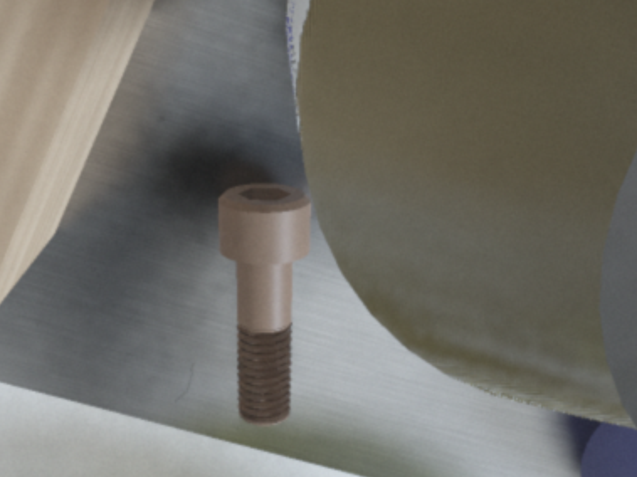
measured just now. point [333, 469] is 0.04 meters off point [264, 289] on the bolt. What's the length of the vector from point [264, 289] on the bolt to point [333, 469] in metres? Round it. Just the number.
0.04
